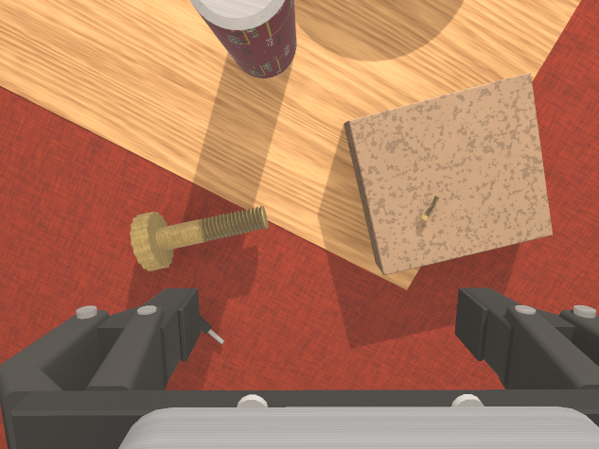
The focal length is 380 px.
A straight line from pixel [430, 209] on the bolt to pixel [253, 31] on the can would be 18 cm long.
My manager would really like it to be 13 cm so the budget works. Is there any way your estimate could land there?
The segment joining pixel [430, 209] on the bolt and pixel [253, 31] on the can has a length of 18 cm.
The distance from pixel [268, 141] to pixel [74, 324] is 25.3 cm.
